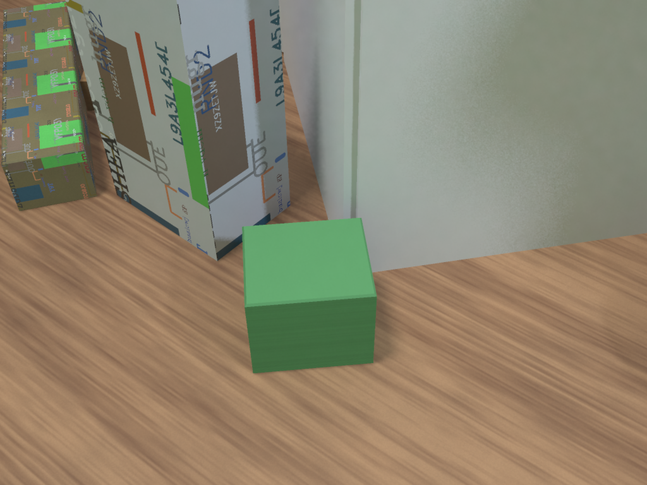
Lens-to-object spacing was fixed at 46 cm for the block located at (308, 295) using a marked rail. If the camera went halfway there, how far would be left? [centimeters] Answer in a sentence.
That would be 23 cm.
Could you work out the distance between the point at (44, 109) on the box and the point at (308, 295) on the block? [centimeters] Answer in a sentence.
I get 31.7 cm.
